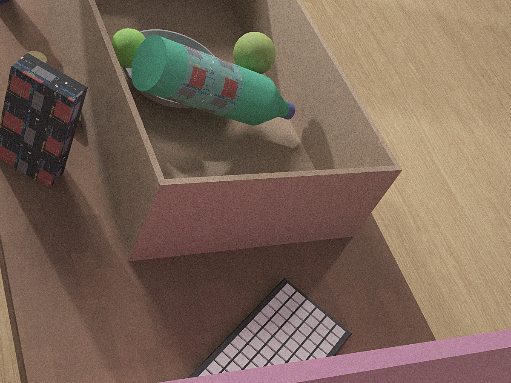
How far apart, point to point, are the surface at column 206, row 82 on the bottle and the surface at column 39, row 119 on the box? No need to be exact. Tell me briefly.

~27 cm

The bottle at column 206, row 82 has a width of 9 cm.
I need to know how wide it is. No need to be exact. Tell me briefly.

9 cm

